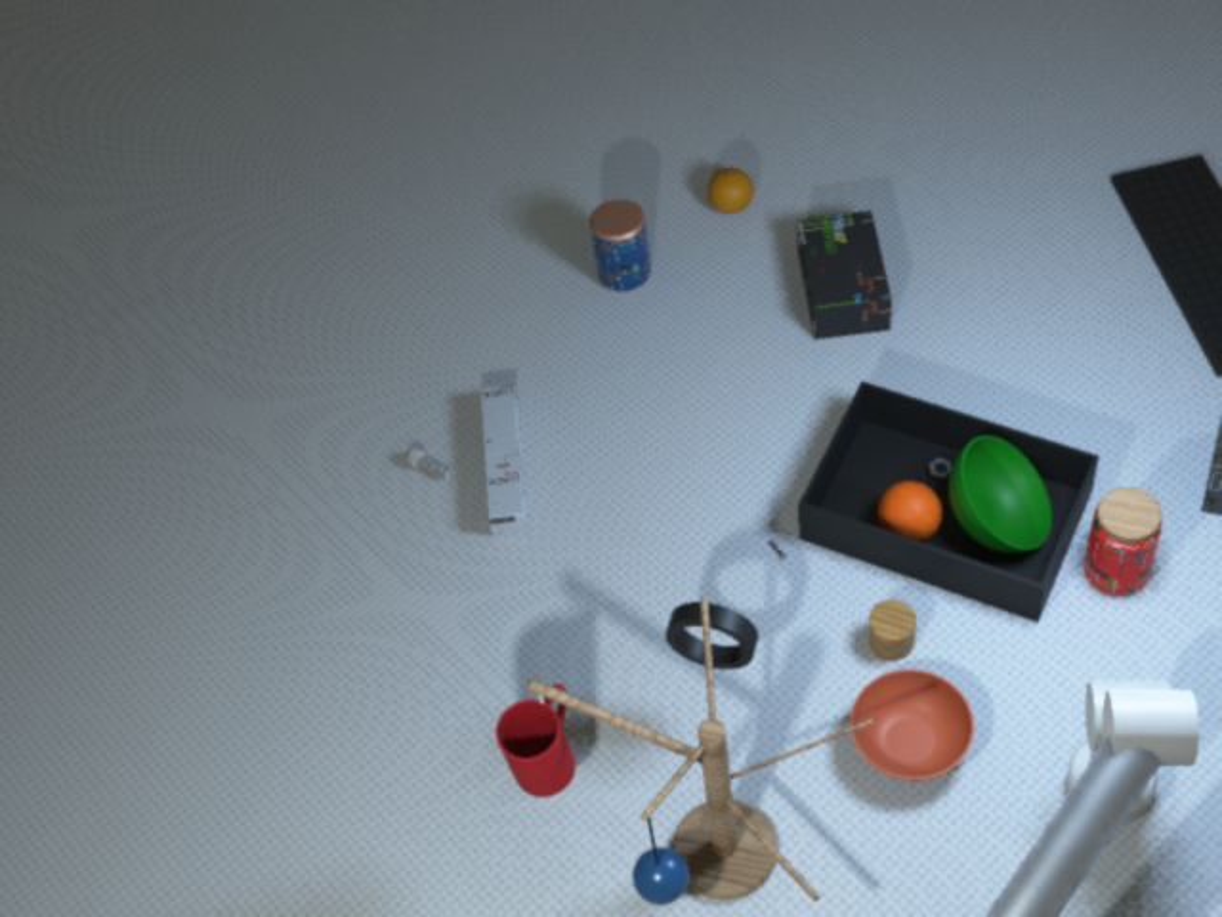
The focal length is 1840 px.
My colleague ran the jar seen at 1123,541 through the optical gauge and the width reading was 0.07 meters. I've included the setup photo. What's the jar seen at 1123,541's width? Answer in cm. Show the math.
Actual size = 7.0 cm (from the question)
Answer: 7.0 cm
